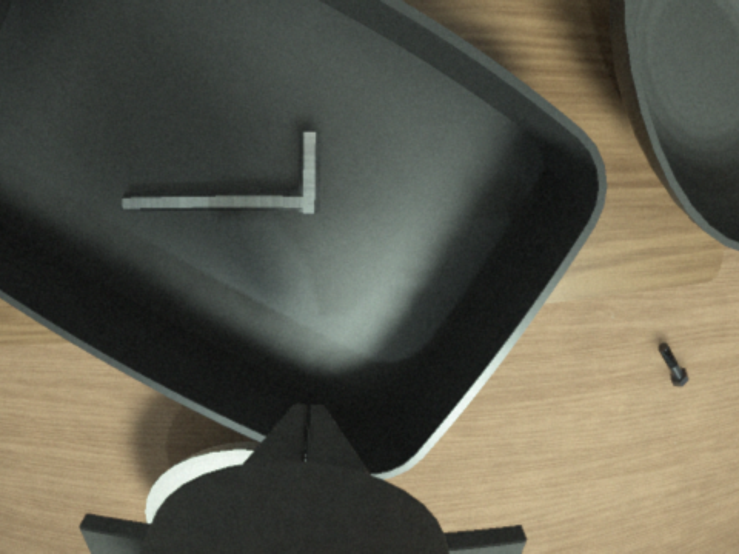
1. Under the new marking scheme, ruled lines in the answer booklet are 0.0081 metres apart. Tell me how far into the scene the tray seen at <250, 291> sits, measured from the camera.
0.18 metres.
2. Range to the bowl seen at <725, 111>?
0.17 metres.
